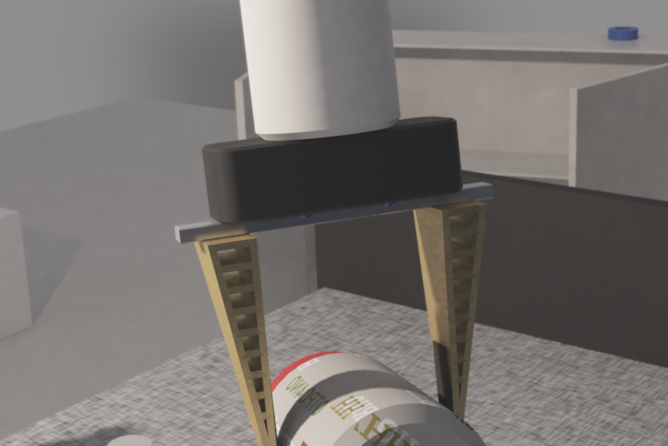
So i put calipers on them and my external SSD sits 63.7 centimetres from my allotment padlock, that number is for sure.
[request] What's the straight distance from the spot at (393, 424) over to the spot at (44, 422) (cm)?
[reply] 91.9
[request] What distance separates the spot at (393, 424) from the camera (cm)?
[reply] 47.5
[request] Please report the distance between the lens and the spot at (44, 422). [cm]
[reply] 132.7
